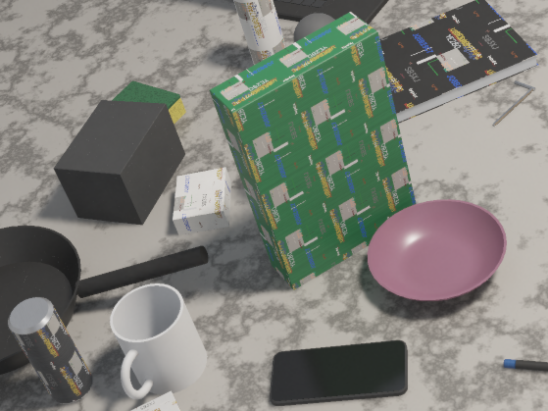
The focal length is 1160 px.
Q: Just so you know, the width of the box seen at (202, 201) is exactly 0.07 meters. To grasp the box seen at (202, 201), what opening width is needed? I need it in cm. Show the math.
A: Physical size ≈ 7.0 cm (given)
So the width is 7.0 cm.
